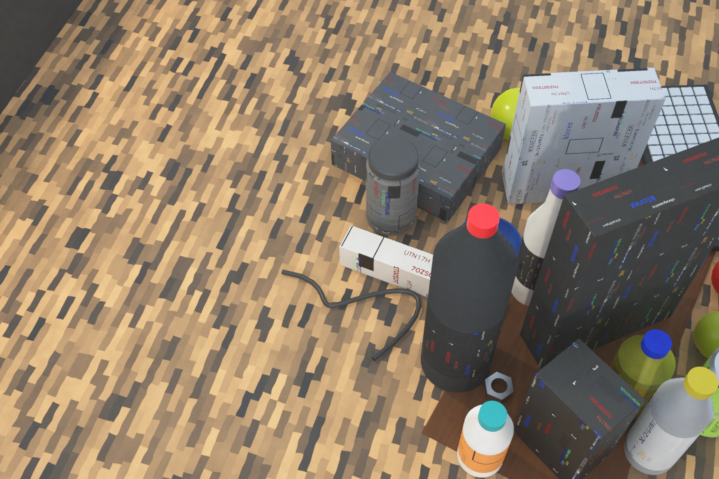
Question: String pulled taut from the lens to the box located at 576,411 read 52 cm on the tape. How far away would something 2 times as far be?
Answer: 104 cm

